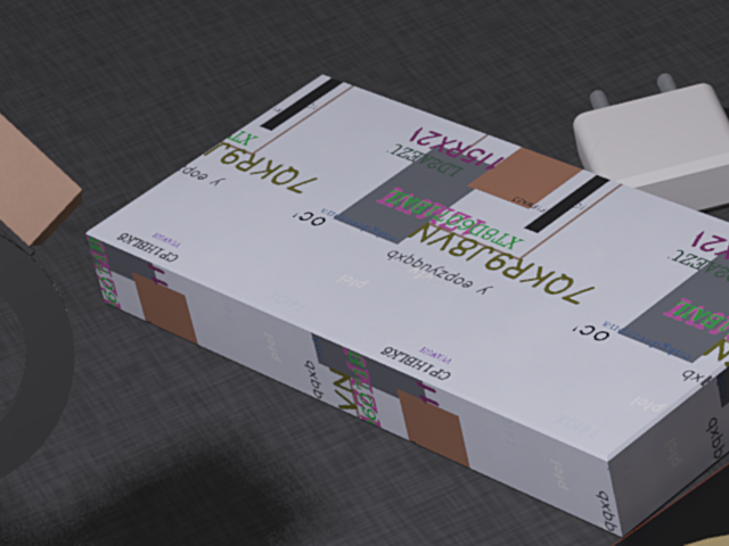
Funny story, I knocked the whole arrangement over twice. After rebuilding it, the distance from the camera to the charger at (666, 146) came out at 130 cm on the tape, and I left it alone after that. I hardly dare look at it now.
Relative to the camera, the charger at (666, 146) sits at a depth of 130 cm.
